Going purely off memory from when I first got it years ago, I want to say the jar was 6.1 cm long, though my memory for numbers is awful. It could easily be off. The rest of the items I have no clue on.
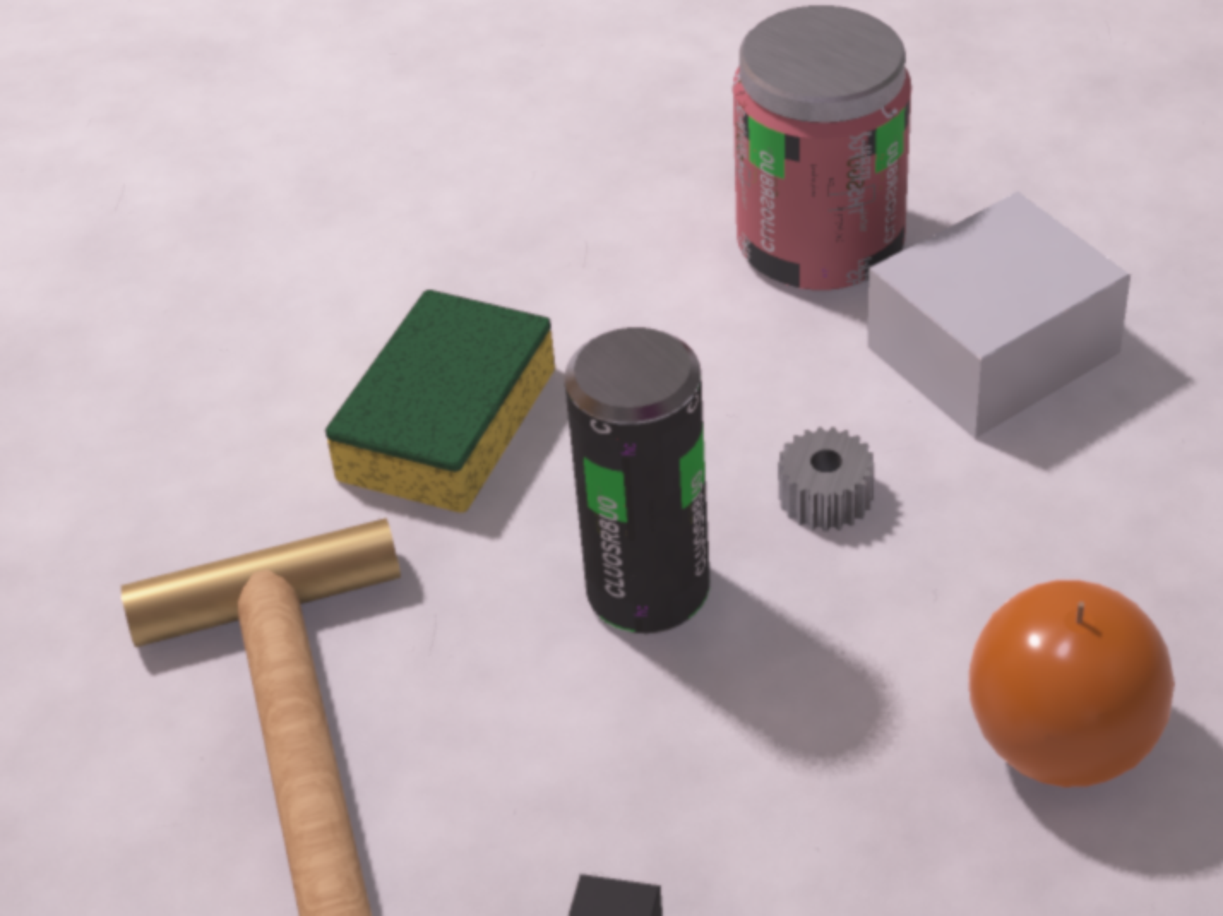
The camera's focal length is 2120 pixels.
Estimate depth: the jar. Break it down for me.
Physical span ≈ 13.9 cm
Edge pixels: (822, 5), (822, 290)
Span in pixels = 290 − 5 = 285 px
Depth = focal length × physical span ÷ span in pixels = 2120 × 13.9 ÷ 285 = 103.4 cm
